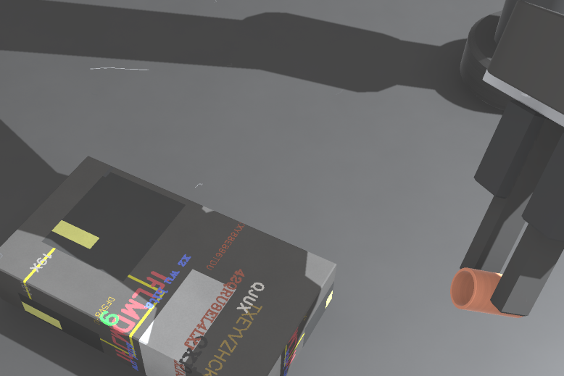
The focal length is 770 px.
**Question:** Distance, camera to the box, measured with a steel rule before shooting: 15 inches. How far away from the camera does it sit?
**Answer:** 15 inches.

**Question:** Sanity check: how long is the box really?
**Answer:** 6.3 inches.

